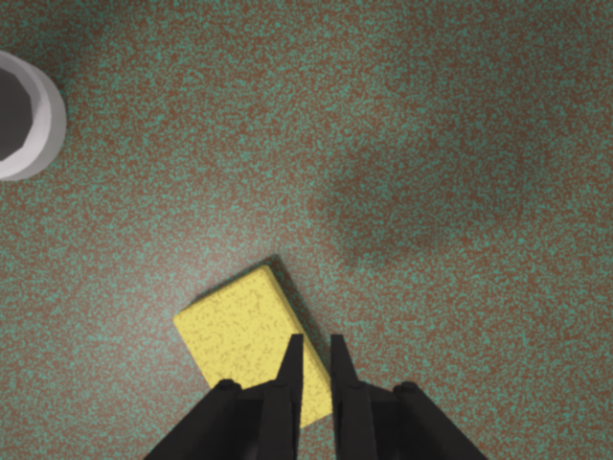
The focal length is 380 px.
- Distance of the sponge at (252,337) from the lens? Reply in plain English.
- The sponge at (252,337) sits about 258 mm away.
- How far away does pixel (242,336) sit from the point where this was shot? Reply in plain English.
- The camera is 258 mm from pixel (242,336).
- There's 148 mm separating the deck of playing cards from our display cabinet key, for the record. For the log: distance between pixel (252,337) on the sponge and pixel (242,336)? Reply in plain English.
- Straight line: 6 mm.
